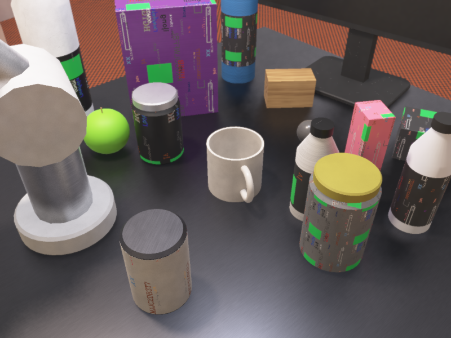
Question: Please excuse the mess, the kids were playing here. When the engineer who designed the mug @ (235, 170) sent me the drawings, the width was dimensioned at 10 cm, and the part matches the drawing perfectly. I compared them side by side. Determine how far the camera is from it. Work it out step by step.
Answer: Physical span: about 10.0 cm (as stated)
Edge pixels: (207, 164), (262, 164)
Span in the image = 262 - 207 = 55 px
Focal length: about 430 px
Distance from the camera = focal length * physical span / span in the image = 430 * 10.0 / 55 = 78.2 cm
